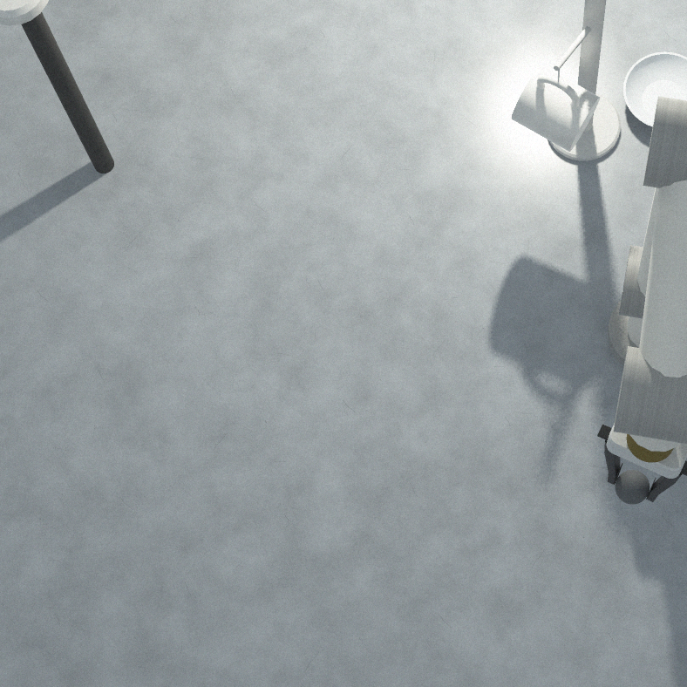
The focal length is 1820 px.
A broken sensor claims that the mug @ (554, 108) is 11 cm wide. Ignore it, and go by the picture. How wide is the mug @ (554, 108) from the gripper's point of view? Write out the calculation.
Depth ≈ 225.5 cm
Edges: (523, 90), (586, 125)
Size in pixels = √((586 - 523)² + (125 - 90)²) = 72 px
Actual size = depth · size in pixels / focal length = 225.5 · 72 / 1820 = 8.9 cm
